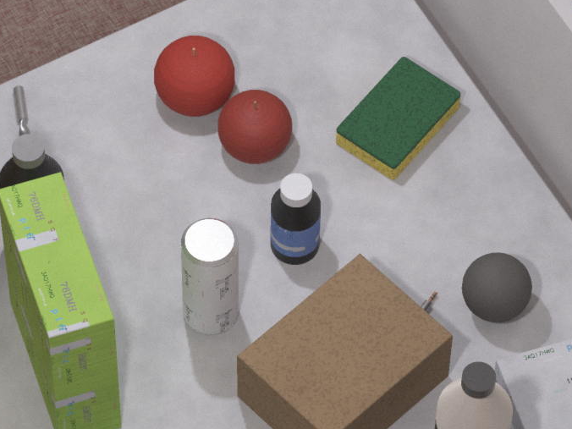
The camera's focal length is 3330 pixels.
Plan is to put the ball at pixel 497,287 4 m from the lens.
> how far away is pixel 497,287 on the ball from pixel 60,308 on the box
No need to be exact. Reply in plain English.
The straight-line distance between pixel 60,308 on the box and pixel 497,287 on the ball is 0.4 m.
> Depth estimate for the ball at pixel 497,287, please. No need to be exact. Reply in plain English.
The camera sees the ball at pixel 497,287 at a depth of 3.1 m.
